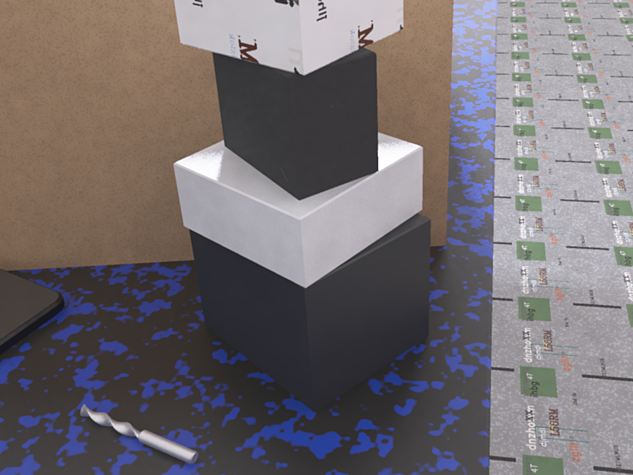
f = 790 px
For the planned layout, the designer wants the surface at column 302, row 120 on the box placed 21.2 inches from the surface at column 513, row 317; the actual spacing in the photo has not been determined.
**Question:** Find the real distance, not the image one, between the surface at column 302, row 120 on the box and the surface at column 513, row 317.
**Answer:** 59.2 inches

